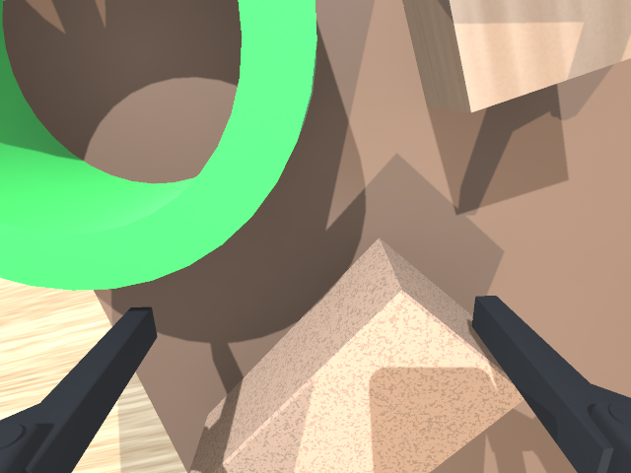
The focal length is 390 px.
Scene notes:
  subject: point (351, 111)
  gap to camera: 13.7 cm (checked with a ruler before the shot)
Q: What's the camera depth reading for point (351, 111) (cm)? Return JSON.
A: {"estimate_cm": 13.7}
